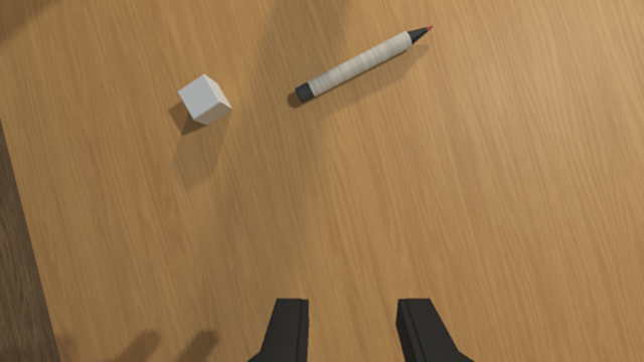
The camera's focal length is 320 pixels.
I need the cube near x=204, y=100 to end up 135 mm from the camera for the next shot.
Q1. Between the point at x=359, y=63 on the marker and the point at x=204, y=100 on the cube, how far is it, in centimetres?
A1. About 13.9 centimeters

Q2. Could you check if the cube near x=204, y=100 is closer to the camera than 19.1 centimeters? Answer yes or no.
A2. No

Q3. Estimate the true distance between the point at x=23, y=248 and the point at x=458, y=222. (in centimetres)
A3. About 149.4 centimeters

